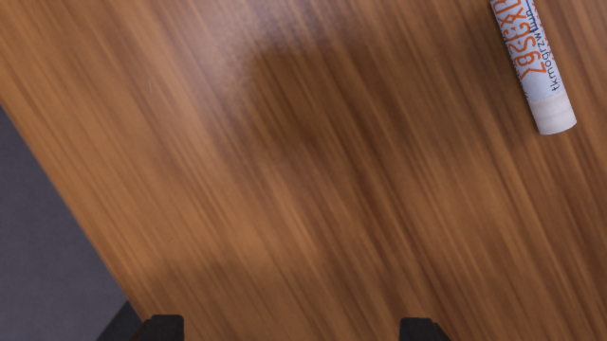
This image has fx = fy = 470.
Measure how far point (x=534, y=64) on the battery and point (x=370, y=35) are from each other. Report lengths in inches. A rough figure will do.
2 inches
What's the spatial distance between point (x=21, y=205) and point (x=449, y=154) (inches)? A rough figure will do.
27 inches
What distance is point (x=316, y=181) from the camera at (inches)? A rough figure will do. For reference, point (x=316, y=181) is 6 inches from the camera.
6 inches
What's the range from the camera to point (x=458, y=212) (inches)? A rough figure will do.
6 inches
